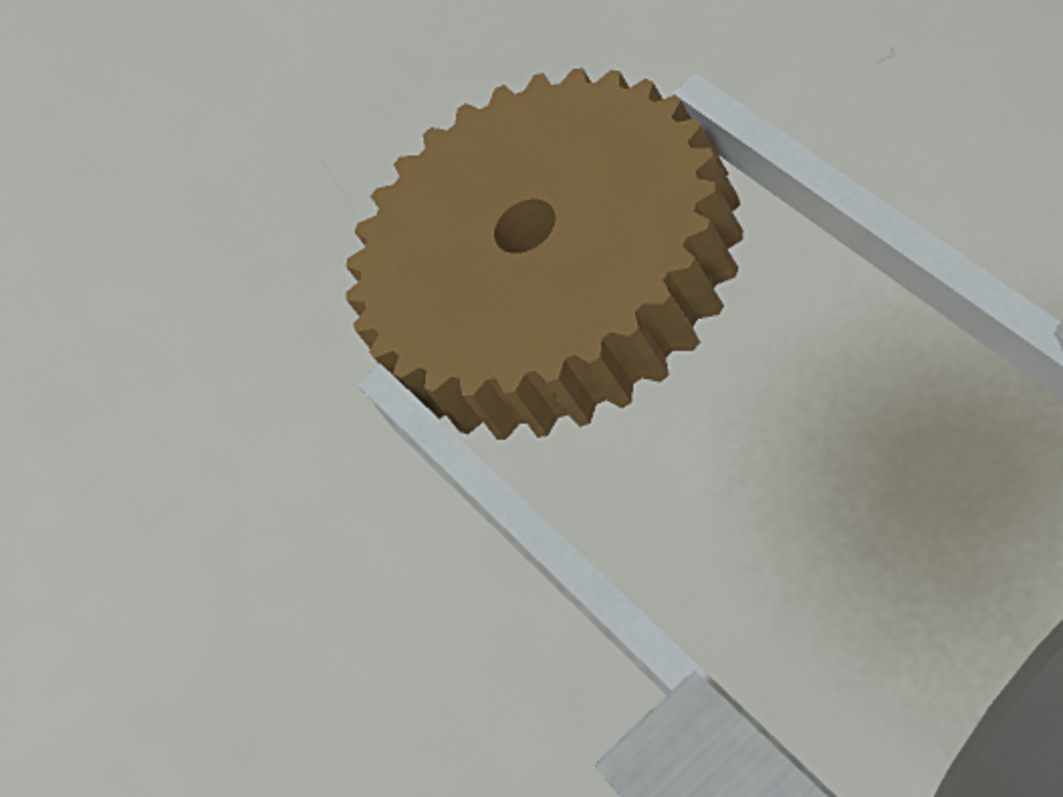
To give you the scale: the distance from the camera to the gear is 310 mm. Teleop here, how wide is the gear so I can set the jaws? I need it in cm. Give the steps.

Depth ≈ 31.0 cm, as given
Edge pixels: (383, 366), (709, 142)
Size in pixels = √((709 − 383)² + (366 − 142)²) = 396 px
Focal length ≈ 2650 px
Actual size = depth × size in pixels ÷ focal length = 31.0 × 396 ÷ 2650 = 4.6 cm
